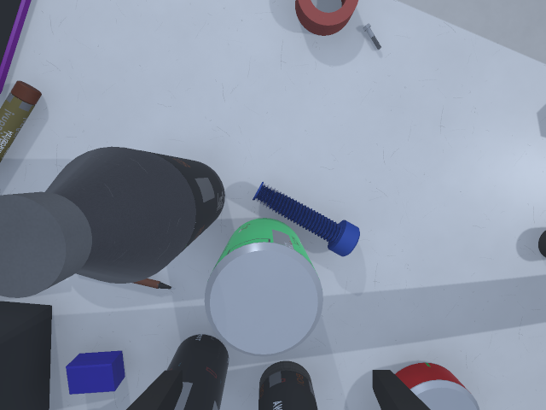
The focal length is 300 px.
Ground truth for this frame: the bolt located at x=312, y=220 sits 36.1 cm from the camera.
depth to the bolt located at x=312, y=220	36.1 cm
